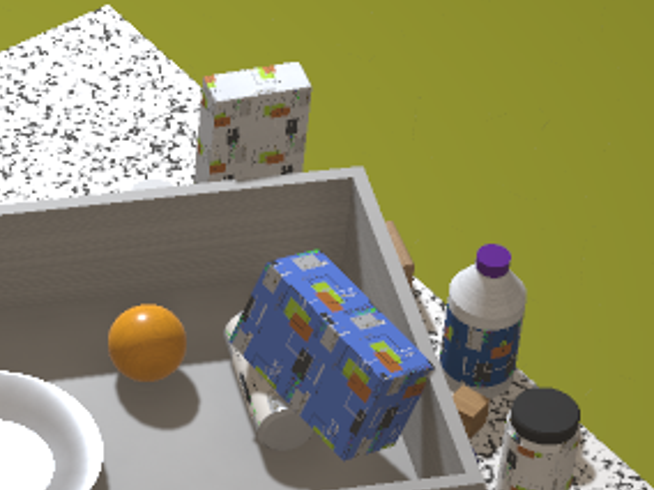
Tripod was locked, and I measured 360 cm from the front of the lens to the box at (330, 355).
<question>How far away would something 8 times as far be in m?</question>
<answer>That comes to 28.8 m.</answer>
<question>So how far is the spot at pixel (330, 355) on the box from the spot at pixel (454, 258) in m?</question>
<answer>I get 1.35 m.</answer>
